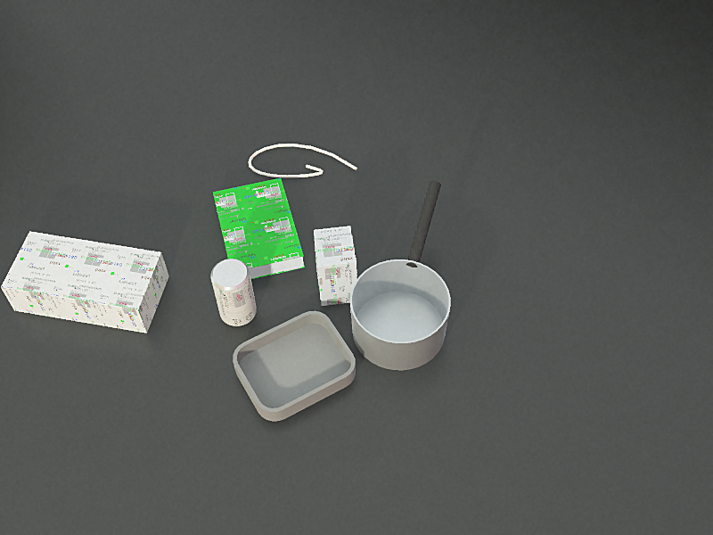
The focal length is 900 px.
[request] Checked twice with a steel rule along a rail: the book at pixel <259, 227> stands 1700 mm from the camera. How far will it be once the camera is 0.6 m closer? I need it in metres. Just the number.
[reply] 1.1
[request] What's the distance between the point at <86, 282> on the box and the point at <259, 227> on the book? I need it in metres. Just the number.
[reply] 0.33
